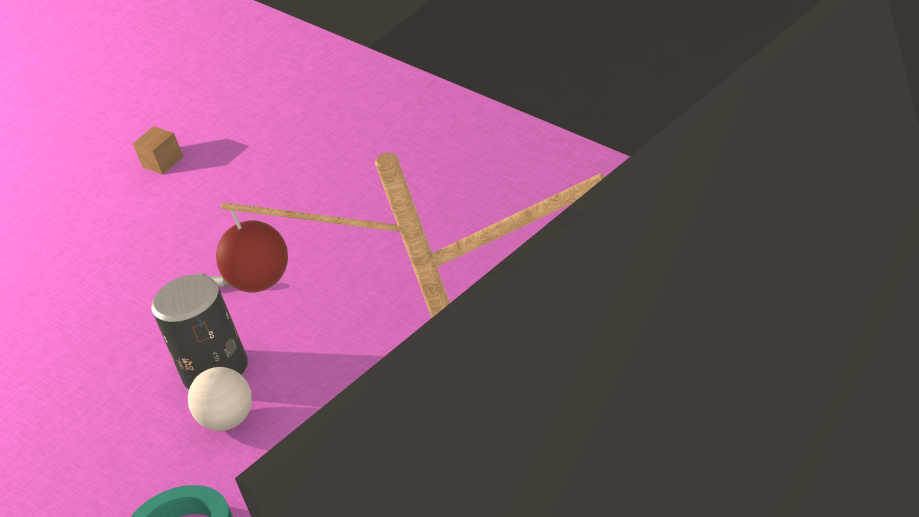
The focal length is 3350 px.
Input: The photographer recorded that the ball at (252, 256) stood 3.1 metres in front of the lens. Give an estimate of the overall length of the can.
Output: Around 0.1 metres.
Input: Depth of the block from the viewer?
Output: Around 3.9 metres.
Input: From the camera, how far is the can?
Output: Around 3.5 metres.
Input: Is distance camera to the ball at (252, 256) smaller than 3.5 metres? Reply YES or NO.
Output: YES.
